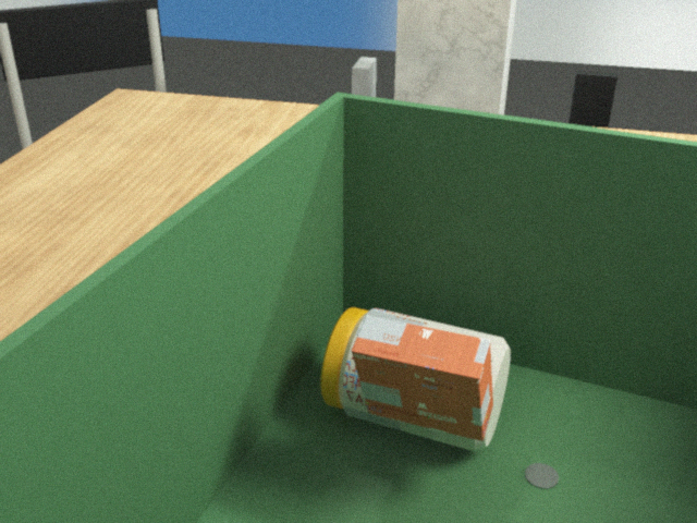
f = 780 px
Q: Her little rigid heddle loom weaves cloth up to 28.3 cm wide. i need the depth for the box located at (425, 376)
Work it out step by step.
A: Physical size: about 8.8 cm
Edges: (355, 364), (491, 391)
Size in the image = sqrt((491 - 355)^2 + (391 - 364)^2) = 139 px
Depth = focal length * physical size / size in the image = 780 * 8.8 / 139 = 49.4 cm
